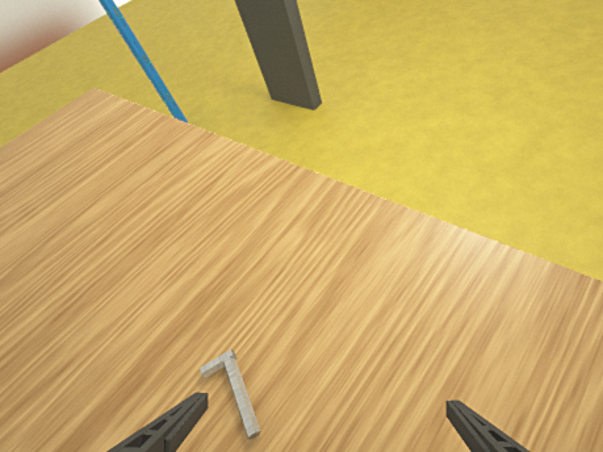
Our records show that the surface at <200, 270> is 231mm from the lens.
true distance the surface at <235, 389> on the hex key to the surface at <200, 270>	89mm
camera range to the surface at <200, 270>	231mm
